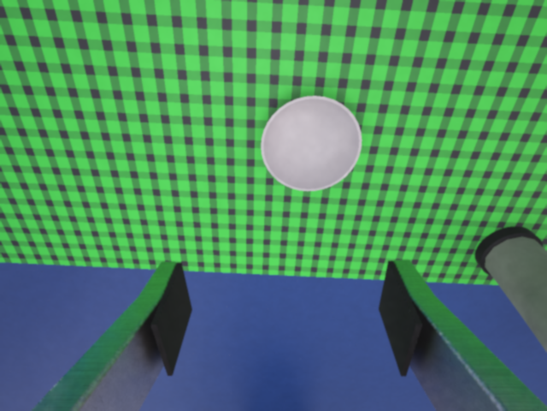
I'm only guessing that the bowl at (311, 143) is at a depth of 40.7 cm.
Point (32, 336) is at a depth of 215.4 cm.
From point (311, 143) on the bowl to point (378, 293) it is 168.3 cm.
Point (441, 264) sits 52.8 cm from the camera.
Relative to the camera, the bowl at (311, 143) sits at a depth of 41.6 cm.
